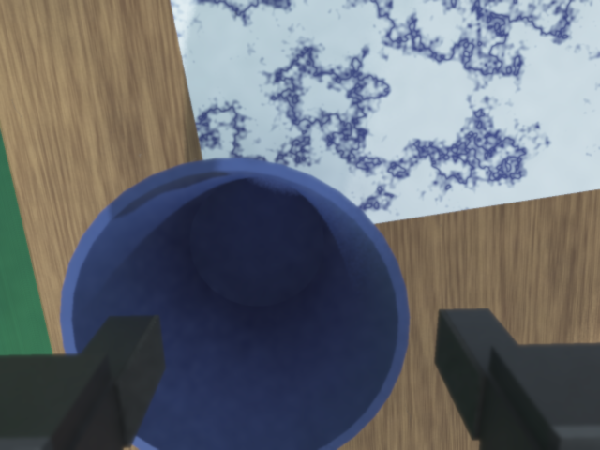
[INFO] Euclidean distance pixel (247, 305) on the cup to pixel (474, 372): 5.3 inches.
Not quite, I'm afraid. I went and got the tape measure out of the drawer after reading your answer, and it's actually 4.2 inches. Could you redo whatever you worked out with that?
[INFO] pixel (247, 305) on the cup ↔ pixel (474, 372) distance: 4.2 inches.
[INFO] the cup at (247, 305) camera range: 6.5 inches.
